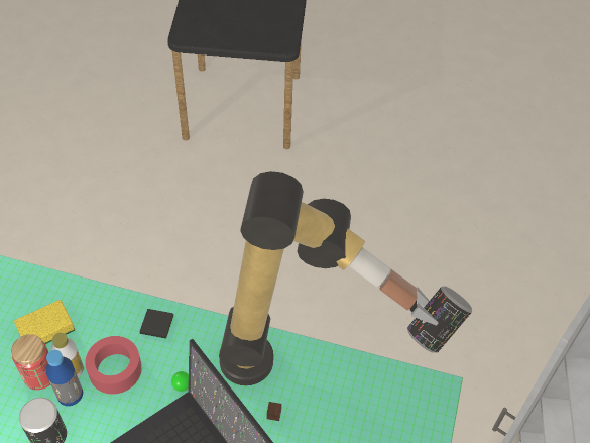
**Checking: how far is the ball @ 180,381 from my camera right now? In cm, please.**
177

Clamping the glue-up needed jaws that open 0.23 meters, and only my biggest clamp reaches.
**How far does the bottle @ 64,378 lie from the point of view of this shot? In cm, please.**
168

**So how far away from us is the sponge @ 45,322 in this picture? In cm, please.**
185

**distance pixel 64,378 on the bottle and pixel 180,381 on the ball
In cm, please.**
24

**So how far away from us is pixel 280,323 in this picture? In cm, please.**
264

